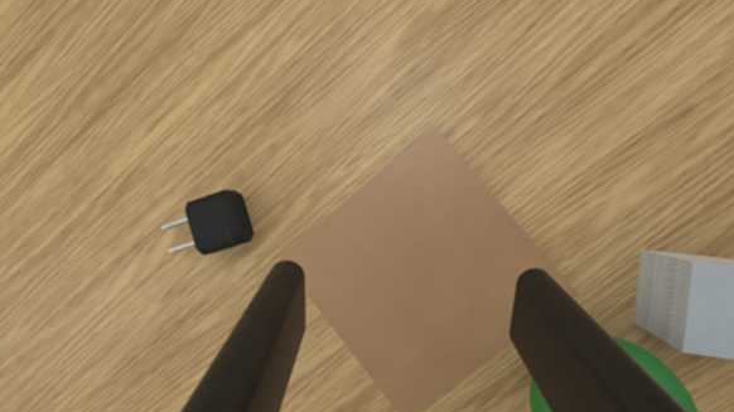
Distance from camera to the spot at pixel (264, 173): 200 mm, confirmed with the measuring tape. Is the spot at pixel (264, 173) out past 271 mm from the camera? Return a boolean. False
